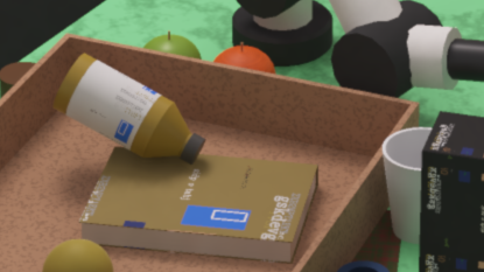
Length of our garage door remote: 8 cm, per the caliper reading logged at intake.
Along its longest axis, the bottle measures 15 cm.
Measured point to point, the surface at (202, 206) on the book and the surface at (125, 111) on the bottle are 13 cm apart.
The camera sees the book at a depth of 253 cm.
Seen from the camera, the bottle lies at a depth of 257 cm.
